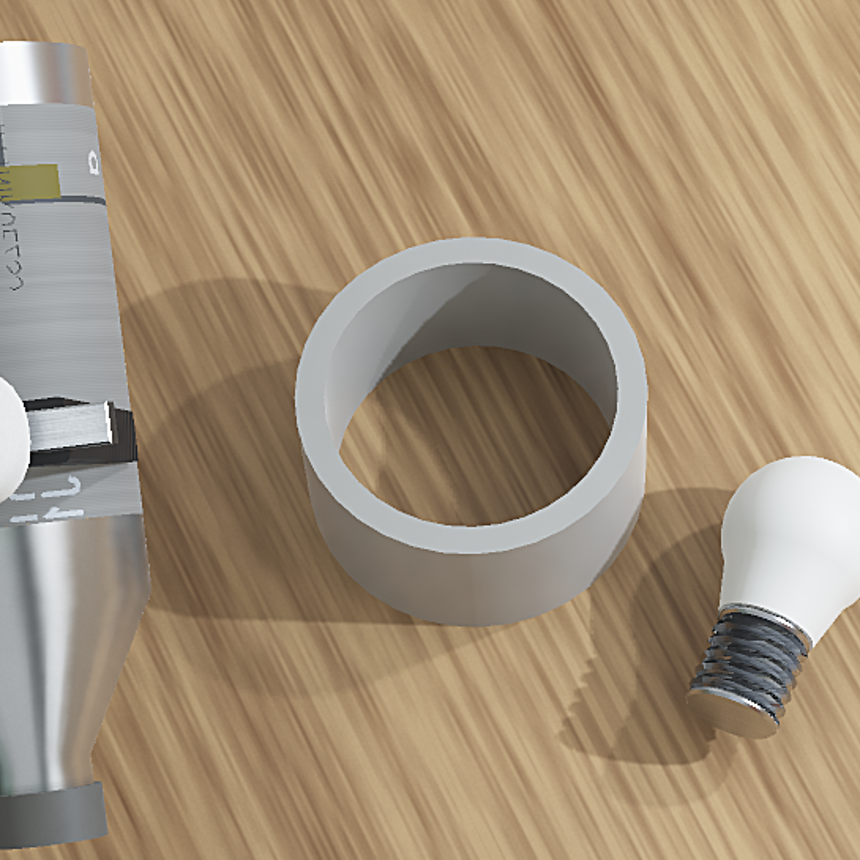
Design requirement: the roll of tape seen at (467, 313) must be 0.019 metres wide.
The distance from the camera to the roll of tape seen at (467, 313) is 0.998 metres.
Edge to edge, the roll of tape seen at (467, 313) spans 0.089 metres.
